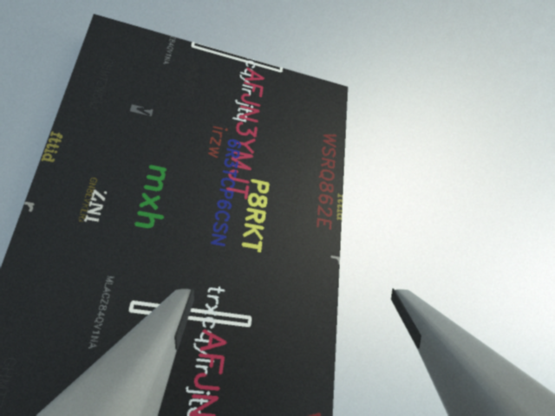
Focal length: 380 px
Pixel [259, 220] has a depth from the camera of 22.8cm.
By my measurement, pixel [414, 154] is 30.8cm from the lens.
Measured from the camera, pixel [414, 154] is 30.8cm away.
